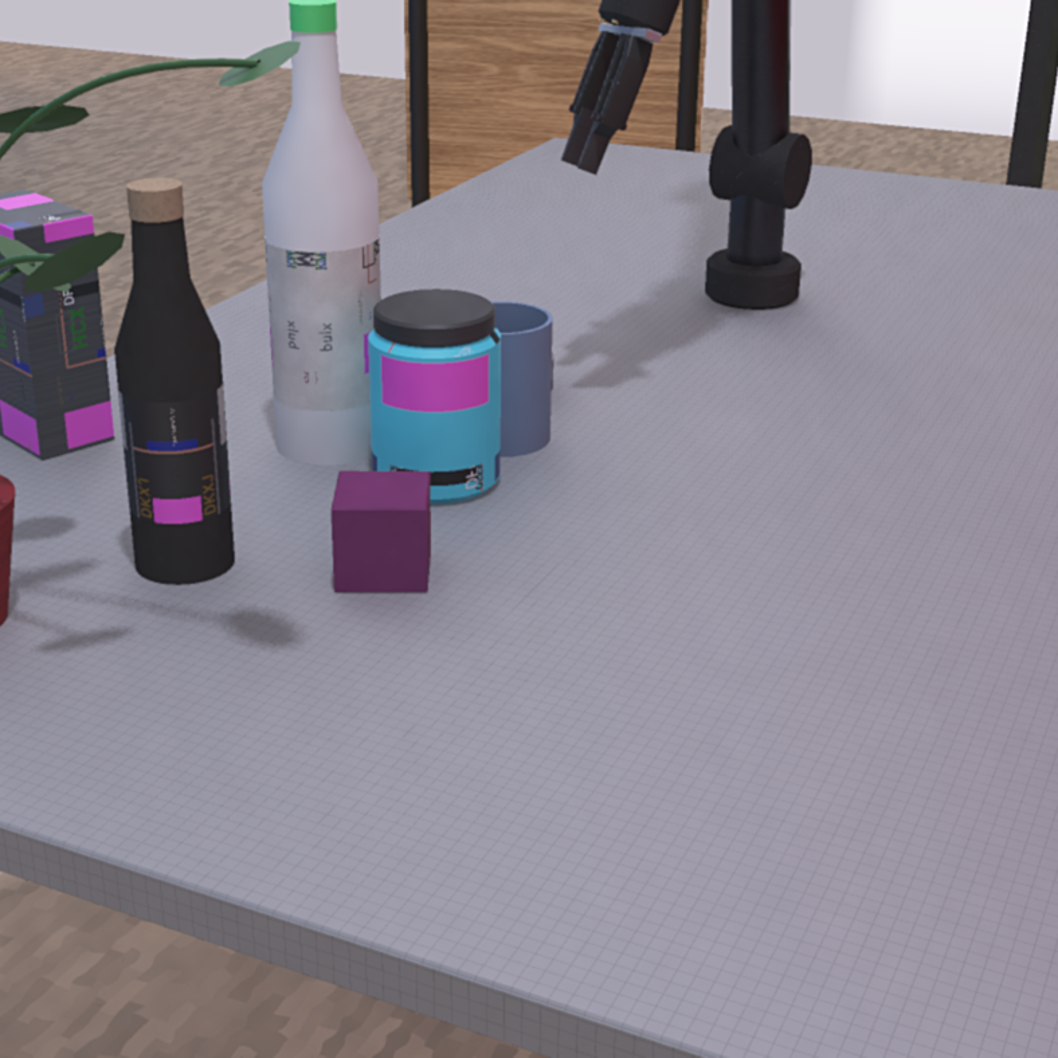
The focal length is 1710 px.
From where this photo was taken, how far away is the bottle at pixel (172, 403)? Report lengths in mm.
959

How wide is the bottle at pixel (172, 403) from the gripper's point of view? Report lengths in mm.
58

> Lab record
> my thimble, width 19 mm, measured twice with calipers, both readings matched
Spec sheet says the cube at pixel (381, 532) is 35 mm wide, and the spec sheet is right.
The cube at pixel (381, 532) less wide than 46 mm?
yes

